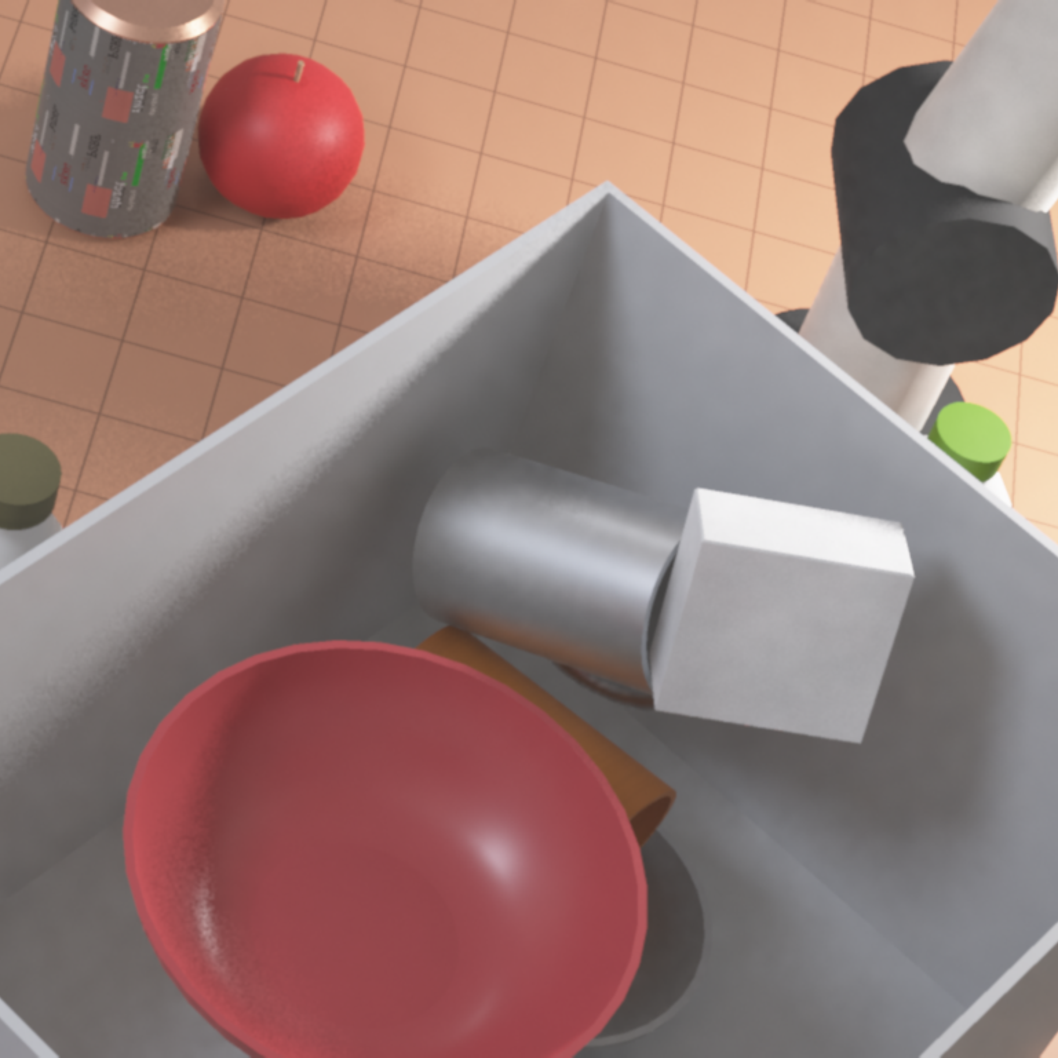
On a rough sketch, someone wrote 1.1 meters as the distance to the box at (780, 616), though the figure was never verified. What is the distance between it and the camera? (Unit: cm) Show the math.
Real span ≈ 7.7 cm
Edges: (666, 597), (894, 636)
Span in the image = √((894 - 666)² + (636 - 597)²) = 231 px
Focal length ≈ 3330 px
Distance from the camera = focal length · real span / span in the image = 3330 · 7.7 / 231 = 111.0 cm
